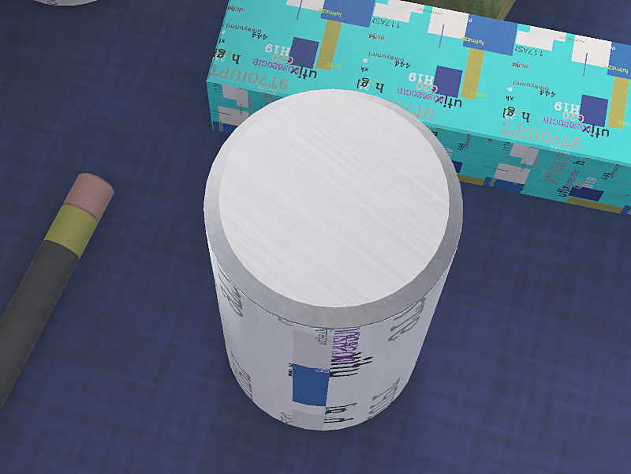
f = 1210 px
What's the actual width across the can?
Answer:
roughly 65 millimetres
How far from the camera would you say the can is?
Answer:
roughly 298 millimetres
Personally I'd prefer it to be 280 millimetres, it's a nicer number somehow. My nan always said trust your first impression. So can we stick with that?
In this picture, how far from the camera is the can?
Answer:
roughly 298 millimetres
